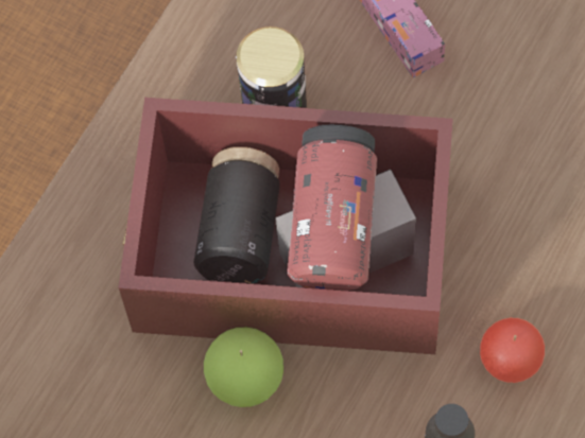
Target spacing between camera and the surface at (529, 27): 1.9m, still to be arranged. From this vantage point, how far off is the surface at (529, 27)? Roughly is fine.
2.1m
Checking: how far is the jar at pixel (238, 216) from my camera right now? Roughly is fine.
1.9m
